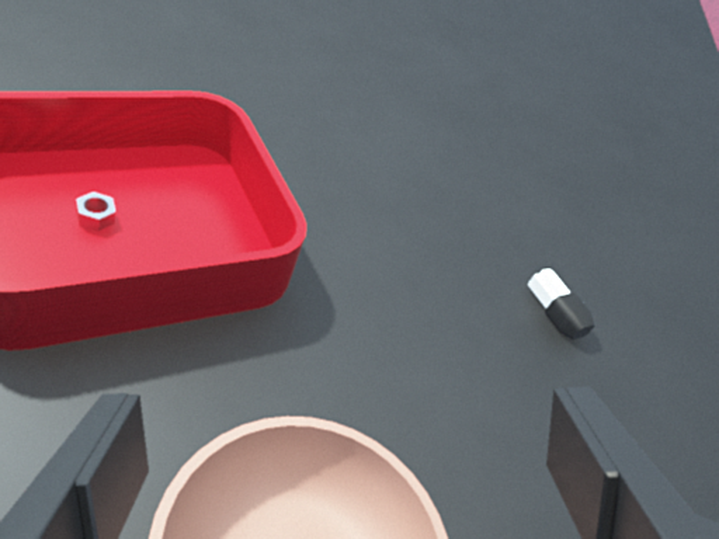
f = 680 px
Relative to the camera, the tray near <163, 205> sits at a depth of 10.8 in.
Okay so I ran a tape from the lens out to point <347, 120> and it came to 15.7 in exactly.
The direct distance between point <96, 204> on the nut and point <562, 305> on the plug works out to 8.5 in.
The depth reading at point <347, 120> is 15.7 in.
